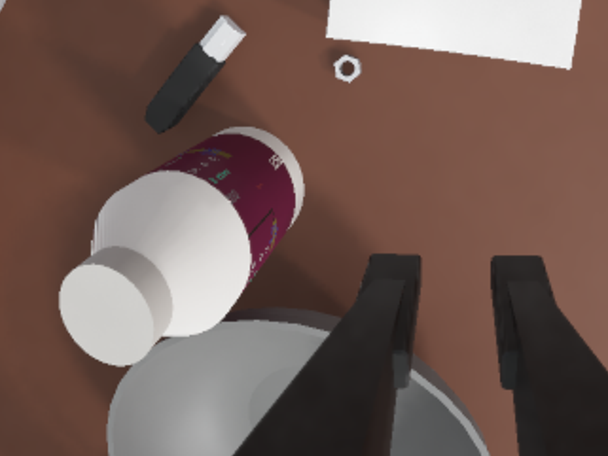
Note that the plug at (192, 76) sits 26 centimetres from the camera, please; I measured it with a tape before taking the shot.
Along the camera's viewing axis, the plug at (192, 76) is 26 centimetres out.
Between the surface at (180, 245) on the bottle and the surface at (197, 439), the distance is 17.2 centimetres.
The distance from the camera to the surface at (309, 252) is 28.6 centimetres.
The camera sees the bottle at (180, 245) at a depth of 18.4 centimetres.
